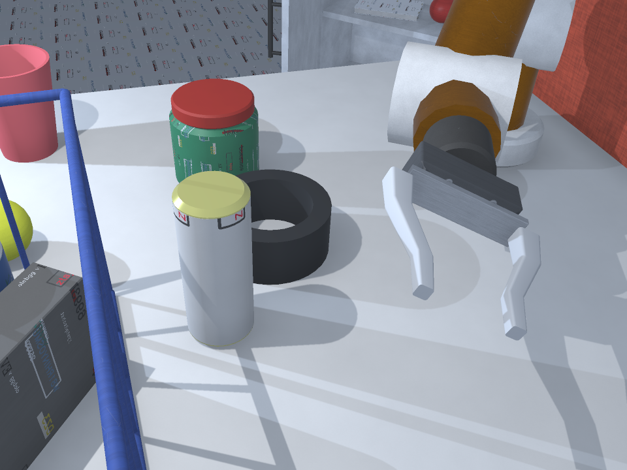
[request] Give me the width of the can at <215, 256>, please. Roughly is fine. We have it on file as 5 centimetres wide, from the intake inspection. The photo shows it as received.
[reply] 5 centimetres
